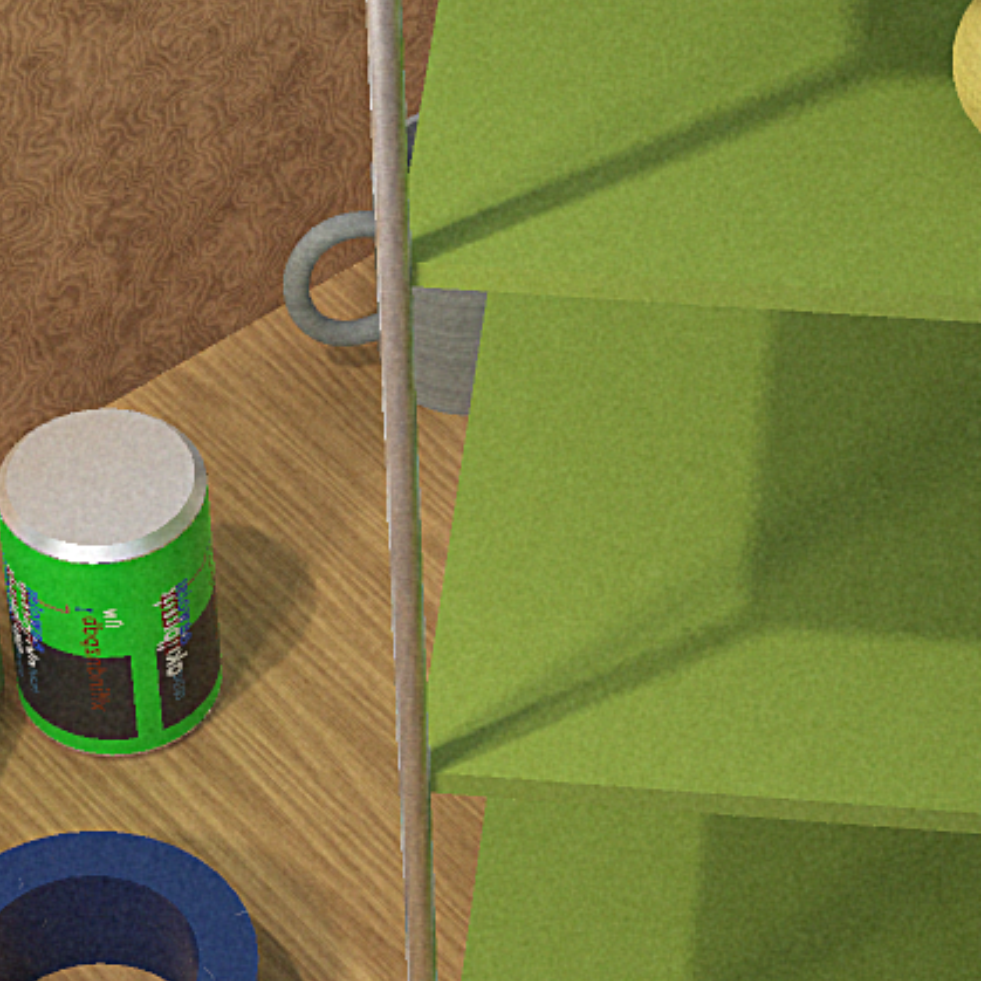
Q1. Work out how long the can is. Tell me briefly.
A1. Maybe 0.13 m.

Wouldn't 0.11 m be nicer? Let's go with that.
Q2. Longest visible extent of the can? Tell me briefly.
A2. It comes to about 0.13 m.

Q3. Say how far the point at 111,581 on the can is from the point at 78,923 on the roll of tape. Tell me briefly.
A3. Roughly 0.12 m.

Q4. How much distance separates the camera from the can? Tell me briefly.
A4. 1.88 m or so.

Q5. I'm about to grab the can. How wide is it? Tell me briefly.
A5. 0.07 m wide.

